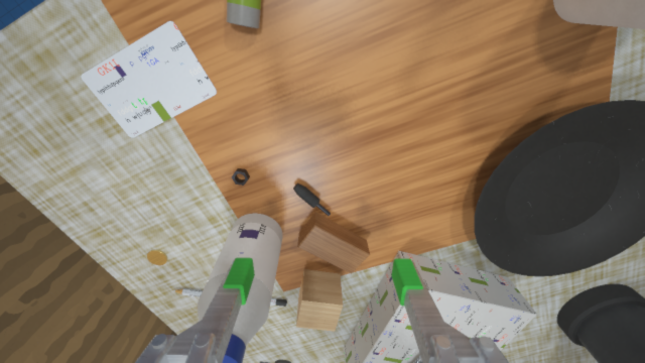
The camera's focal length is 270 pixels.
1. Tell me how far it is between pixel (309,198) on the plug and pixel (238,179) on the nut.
Approx. 6.5 centimeters
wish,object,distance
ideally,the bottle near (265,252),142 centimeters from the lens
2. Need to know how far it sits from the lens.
Approx. 22.5 centimeters
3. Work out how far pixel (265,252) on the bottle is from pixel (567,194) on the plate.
Approx. 27.7 centimeters
